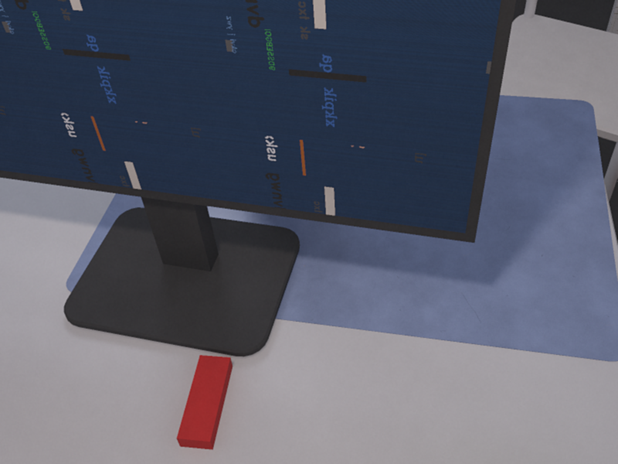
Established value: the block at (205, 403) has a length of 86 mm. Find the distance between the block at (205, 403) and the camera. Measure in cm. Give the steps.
Real size = 8.6 cm (from the question)
Endpoints: (194, 447), (215, 357)
Apparent size = √((215 − 194)² + (447 − 357)²) = 92 px
Focal length ≈ 680 px
Distance = focal length × real size / apparent size = 680 × 8.6 / 92 = 63.6 cm
